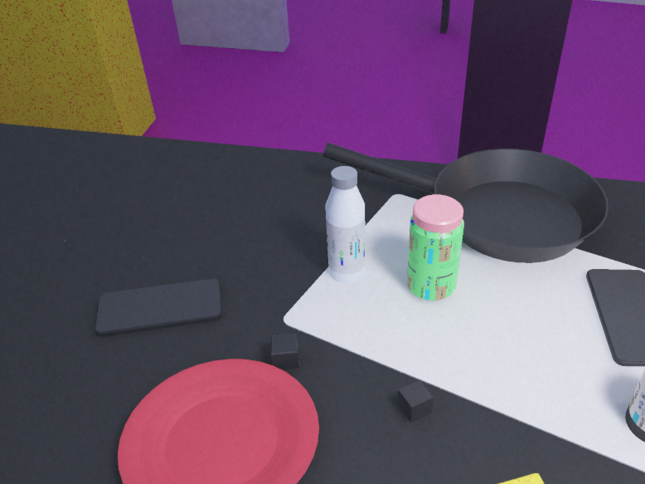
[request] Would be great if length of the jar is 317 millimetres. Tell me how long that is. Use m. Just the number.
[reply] 0.128
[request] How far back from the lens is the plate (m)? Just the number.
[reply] 0.659
